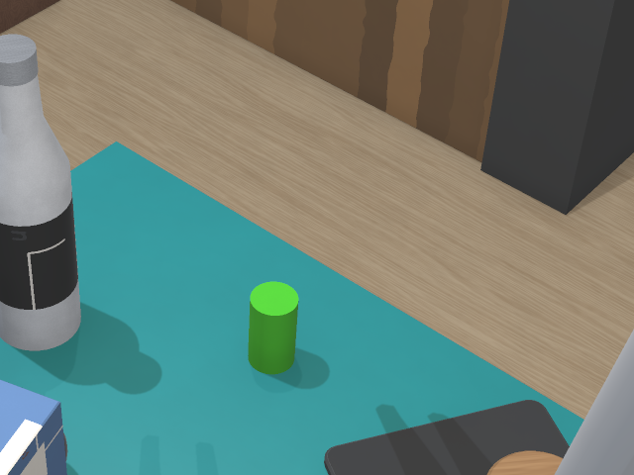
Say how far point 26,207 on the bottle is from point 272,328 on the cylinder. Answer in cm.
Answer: Roughly 18 cm
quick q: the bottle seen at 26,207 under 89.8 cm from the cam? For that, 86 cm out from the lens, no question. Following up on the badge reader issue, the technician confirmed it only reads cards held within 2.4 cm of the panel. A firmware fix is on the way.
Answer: Yep
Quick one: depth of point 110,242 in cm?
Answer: Roughly 102 cm
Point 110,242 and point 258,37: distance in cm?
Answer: Roughly 138.8 cm
